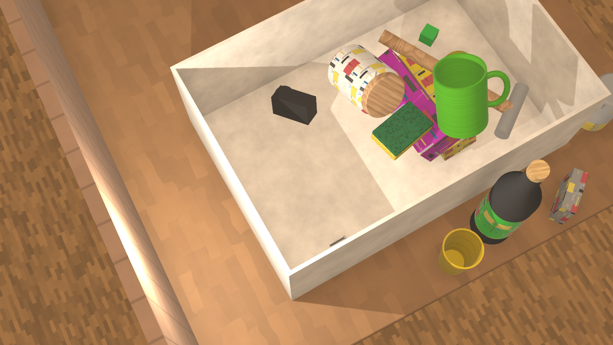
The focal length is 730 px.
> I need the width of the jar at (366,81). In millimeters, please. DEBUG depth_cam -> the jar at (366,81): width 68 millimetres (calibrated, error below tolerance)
68
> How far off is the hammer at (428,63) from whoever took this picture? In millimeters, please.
1045
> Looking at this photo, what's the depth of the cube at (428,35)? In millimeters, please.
1170
